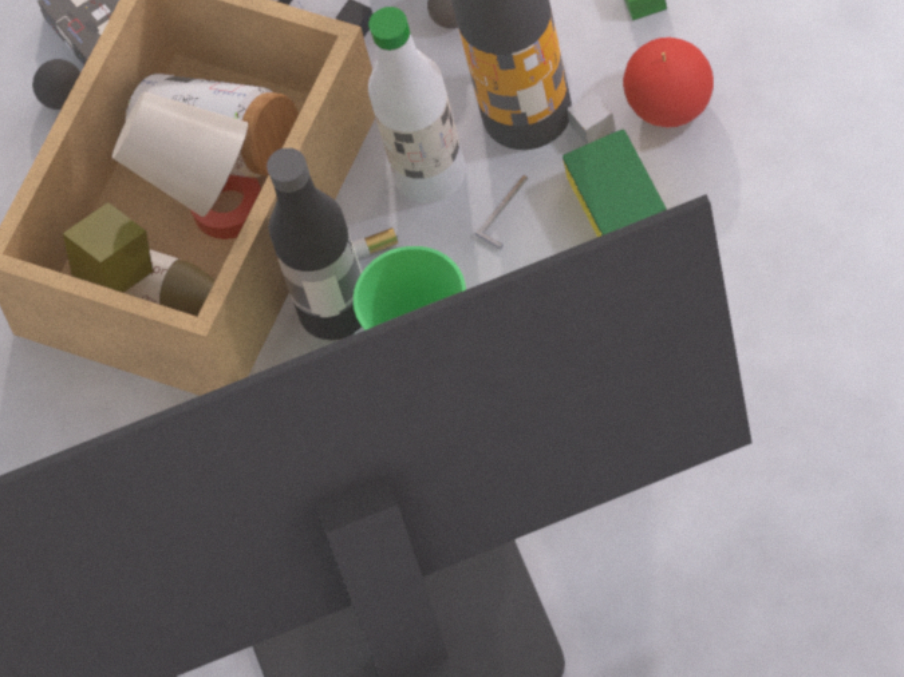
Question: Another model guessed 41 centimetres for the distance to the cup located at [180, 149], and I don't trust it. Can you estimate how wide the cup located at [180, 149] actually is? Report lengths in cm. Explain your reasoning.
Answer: Distance: about 347.4 cm
Opposite edges: (126, 120), (229, 172)
Apparent size = sqrt((229 - 126)^2 + (172 - 120)^2) = 115 px
Focal length: about 4410 px
True size = distance * apparent size / focal length = 347.4 * 115 / 4410 = 9.1 cm
